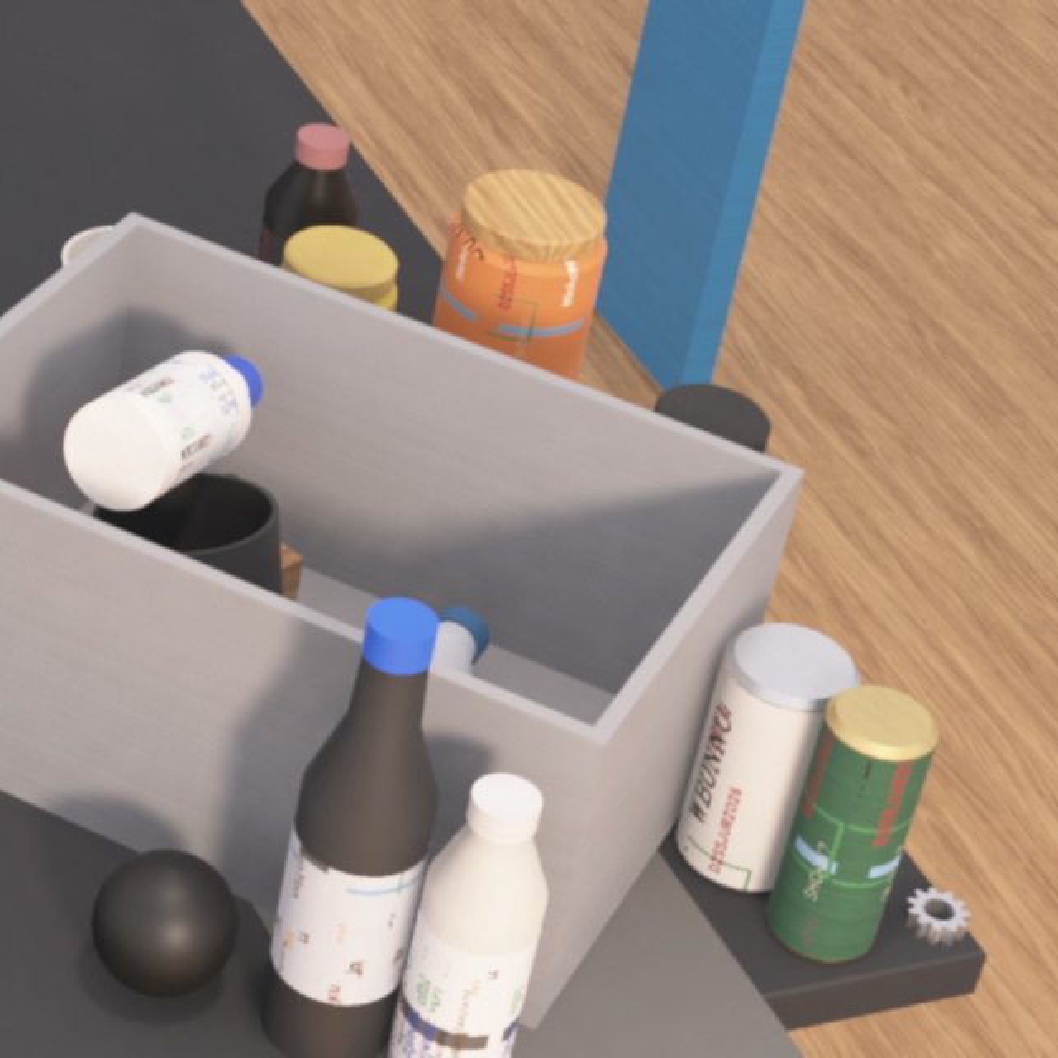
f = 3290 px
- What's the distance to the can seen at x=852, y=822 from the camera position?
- Close to 1.52 m.
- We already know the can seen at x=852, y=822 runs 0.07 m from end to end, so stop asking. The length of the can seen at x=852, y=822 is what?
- 0.07 m, going by the figure you gave.
